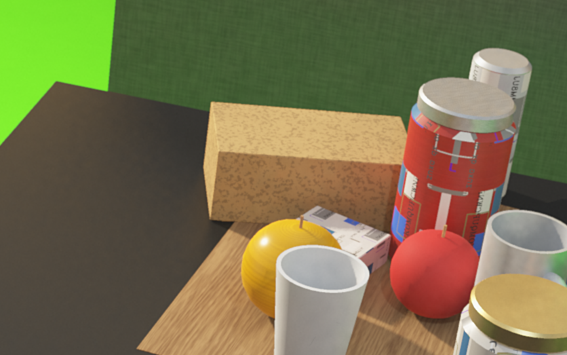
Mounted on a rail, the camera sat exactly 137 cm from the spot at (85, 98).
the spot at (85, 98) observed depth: 137 cm
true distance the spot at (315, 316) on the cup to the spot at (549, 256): 16 cm
